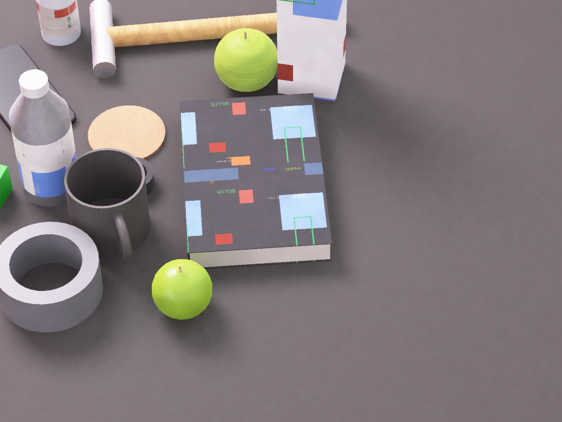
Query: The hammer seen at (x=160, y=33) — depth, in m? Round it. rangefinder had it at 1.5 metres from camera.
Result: 1.5
